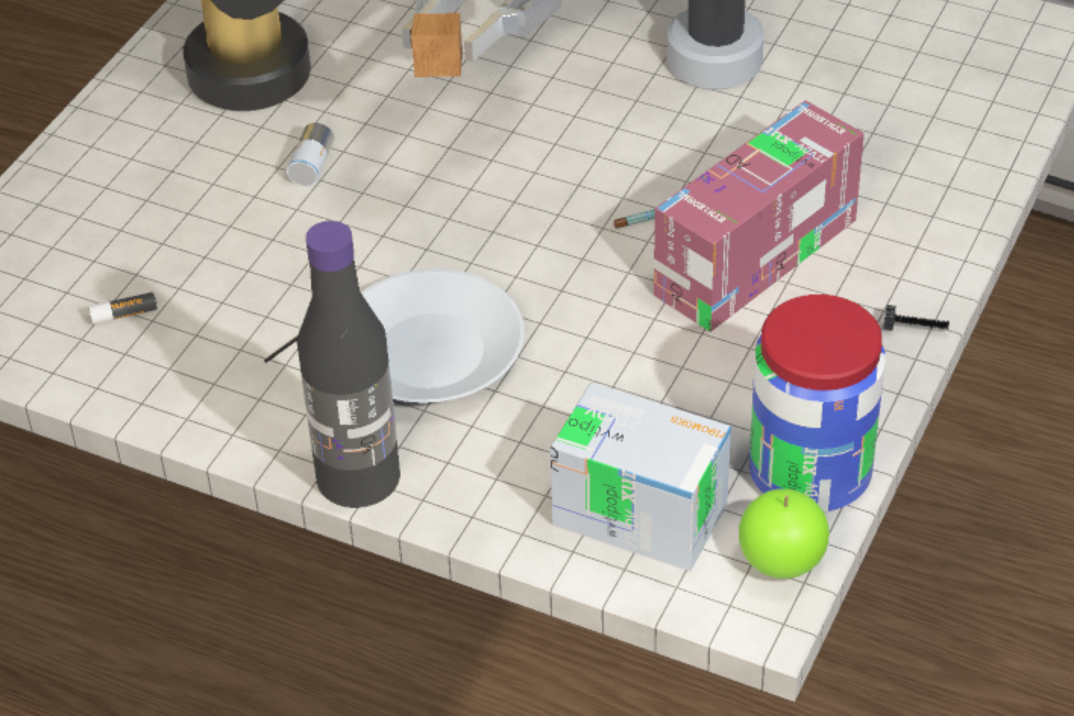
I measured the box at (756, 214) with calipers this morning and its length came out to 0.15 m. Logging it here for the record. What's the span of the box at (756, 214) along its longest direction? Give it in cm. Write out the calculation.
Real size ≈ 15.0 cm (as stated)
There's nothing to calculate: the length is 15.0 cm.
